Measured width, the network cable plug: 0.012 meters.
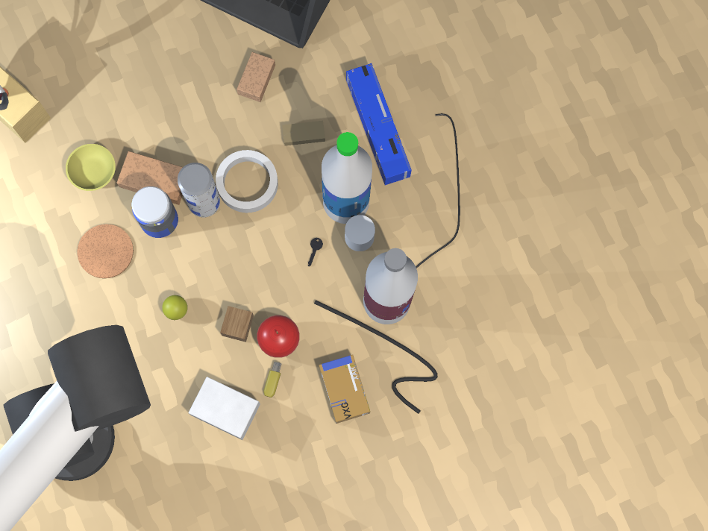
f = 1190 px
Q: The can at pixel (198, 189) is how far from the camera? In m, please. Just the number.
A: 1.82
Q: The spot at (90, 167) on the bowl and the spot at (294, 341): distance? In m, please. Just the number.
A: 0.45
